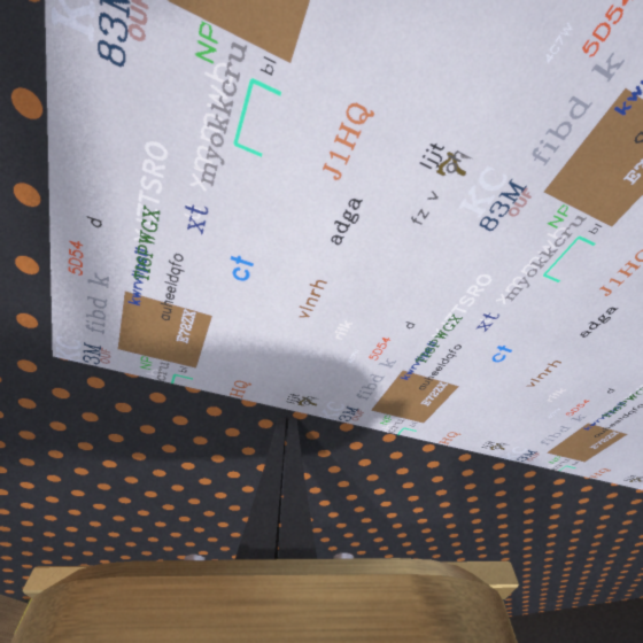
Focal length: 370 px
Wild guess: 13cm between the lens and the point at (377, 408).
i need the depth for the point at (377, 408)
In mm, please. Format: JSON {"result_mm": 139}
